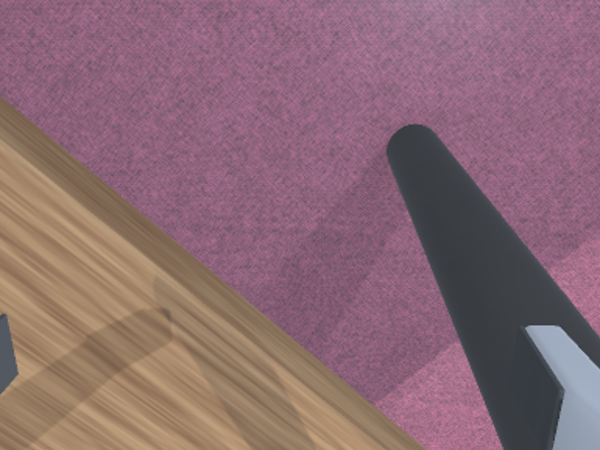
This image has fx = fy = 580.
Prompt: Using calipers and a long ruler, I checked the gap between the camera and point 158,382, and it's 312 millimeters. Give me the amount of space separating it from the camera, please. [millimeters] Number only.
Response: 312

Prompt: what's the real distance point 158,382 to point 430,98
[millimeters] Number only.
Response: 1018

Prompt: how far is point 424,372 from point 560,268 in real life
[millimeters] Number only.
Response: 421

